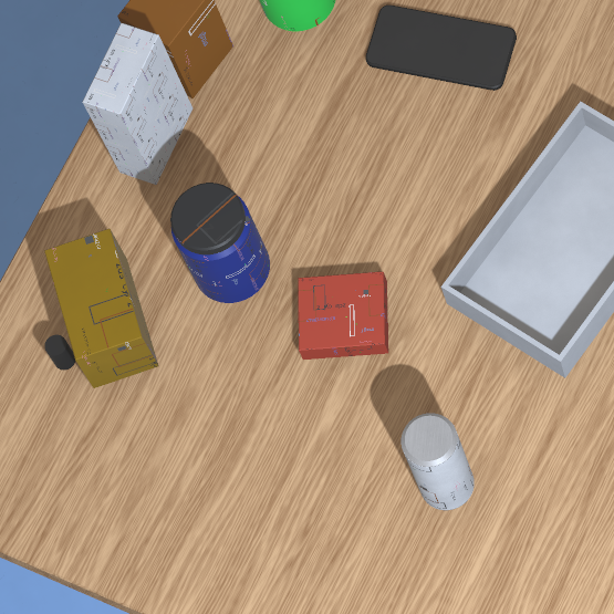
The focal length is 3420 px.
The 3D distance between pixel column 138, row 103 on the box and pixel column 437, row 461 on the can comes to 0.48 meters.
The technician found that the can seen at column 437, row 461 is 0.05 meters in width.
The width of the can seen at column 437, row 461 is 0.05 meters.
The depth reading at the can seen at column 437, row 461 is 3.01 meters.
